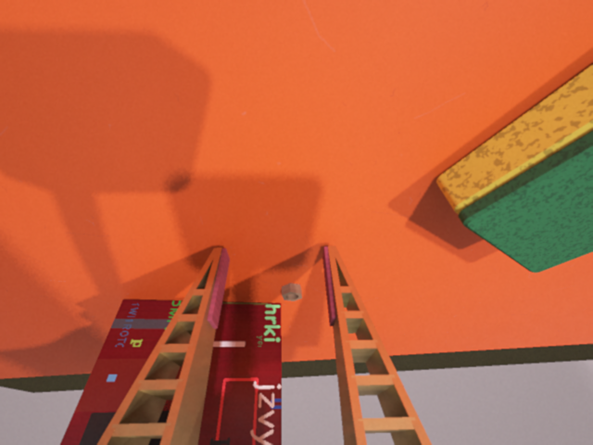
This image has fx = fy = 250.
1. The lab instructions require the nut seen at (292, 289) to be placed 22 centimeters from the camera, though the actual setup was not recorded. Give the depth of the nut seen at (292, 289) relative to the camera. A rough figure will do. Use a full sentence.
The nut seen at (292, 289) is at a depth of 17 centimeters.
